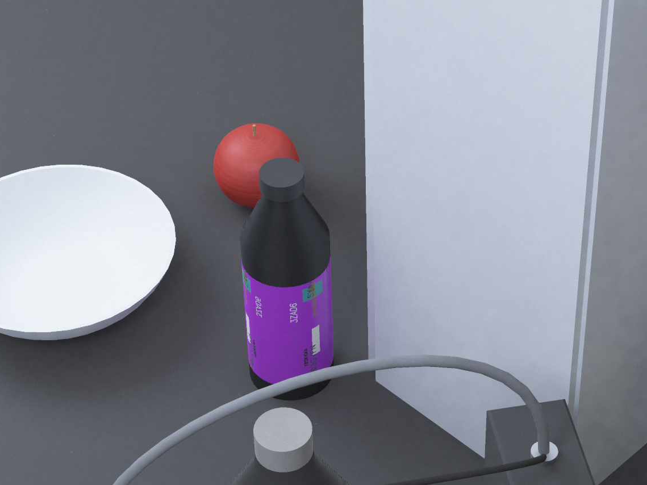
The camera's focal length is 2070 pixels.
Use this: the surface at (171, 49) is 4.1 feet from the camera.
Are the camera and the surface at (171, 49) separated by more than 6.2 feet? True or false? false
